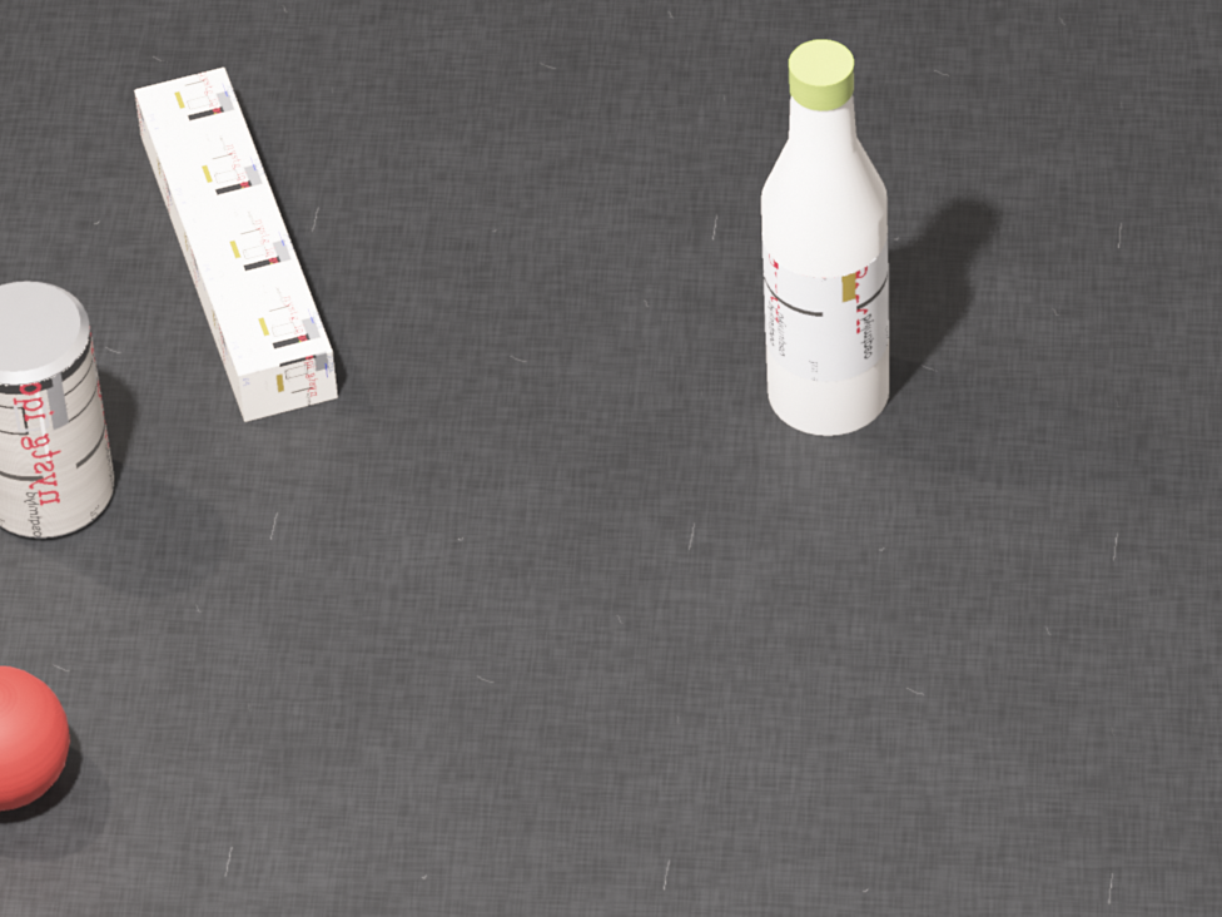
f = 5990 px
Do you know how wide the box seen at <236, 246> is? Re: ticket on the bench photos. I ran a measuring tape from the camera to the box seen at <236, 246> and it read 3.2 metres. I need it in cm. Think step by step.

Distance = 320.0 cm (given)
Edge pixels: (186, 262), (283, 226)
Size in pixels = √((283 − 186)² + (262 − 226)²) = 103 px
Actual size = distance × size in pixels ÷ focal length = 320.0 × 103 ÷ 5990 = 5.5 cm
